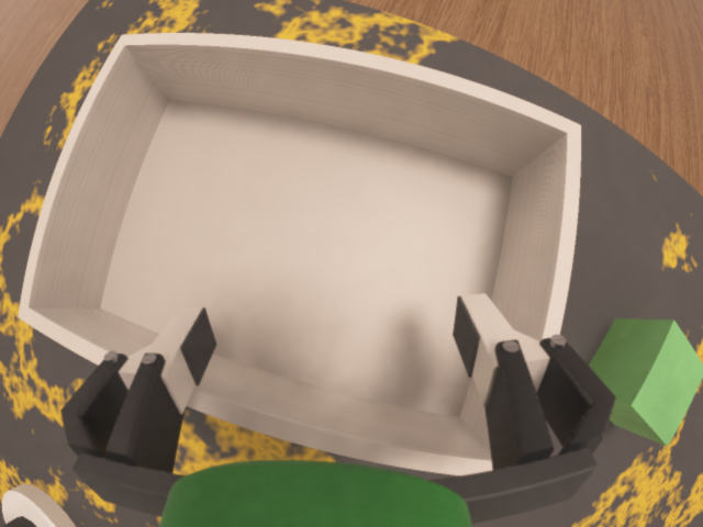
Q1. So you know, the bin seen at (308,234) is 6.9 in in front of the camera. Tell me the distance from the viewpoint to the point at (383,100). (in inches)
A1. 5.7 in.

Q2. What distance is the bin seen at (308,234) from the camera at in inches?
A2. 6.9 in.

